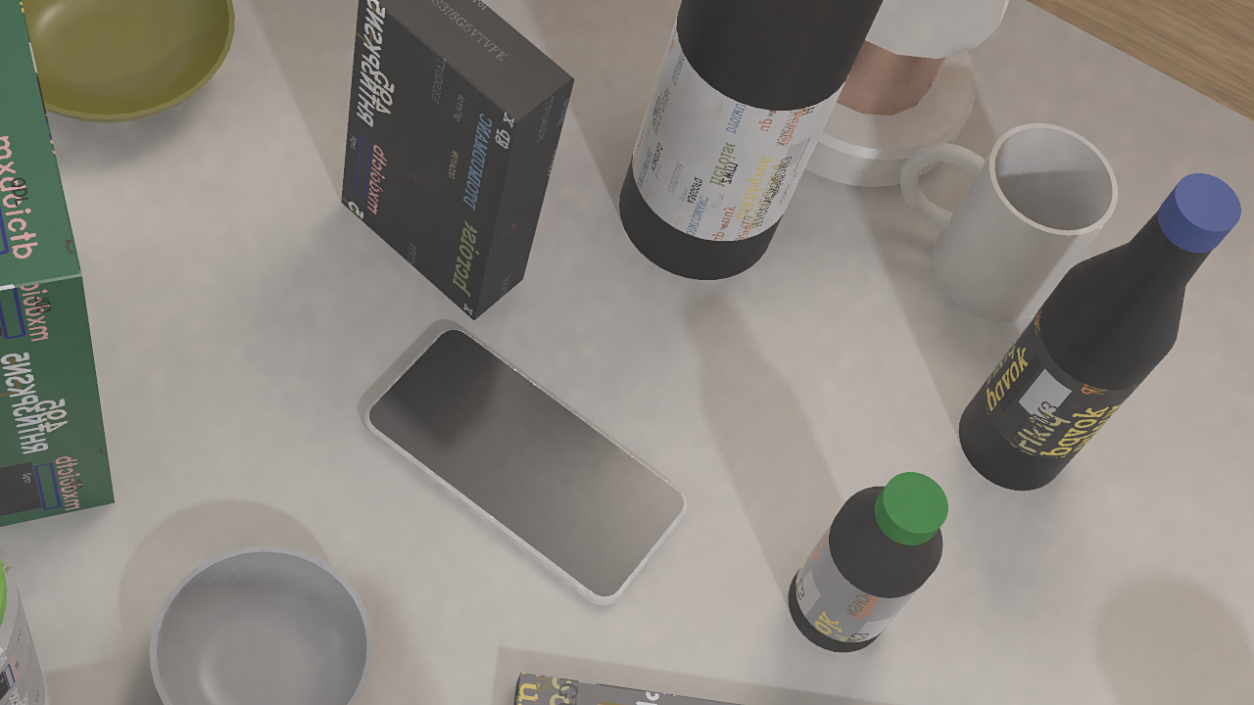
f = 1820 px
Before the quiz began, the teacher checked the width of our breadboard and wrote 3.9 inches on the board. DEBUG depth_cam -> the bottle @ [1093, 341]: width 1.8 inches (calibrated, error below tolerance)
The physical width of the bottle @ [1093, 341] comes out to 1.8 inches.
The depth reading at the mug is 29.6 inches.
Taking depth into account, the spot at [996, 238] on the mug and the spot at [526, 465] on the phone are 8.5 inches apart.
